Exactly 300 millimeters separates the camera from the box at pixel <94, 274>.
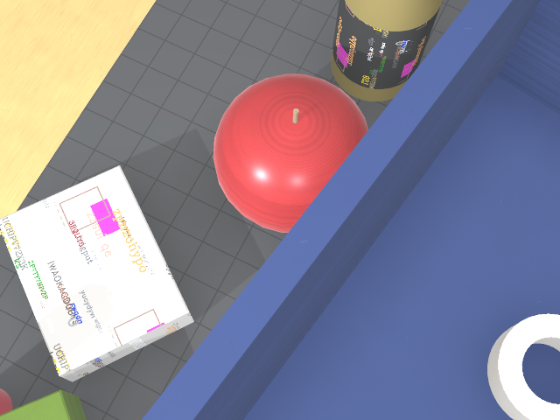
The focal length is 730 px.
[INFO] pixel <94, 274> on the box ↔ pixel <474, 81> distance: 167 millimeters
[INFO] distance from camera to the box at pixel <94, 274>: 300 millimeters
